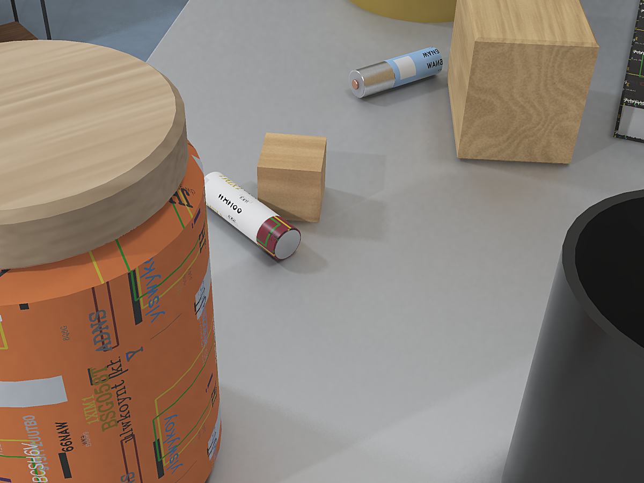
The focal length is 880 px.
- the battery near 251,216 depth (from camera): 35 cm
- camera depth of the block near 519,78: 37 cm
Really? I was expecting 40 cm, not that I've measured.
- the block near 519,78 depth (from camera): 37 cm
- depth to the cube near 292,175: 35 cm
